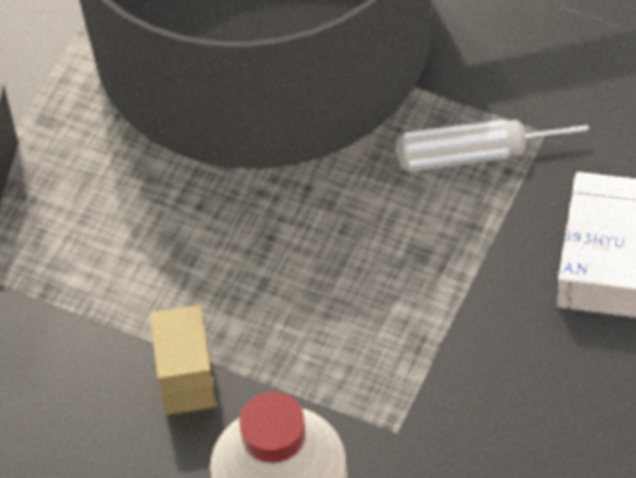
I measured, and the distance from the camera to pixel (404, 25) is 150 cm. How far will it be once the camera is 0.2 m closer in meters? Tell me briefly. Going by the figure you gave, it's 1.3 m.
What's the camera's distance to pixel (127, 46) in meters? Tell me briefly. The camera is 1.48 m from pixel (127, 46).
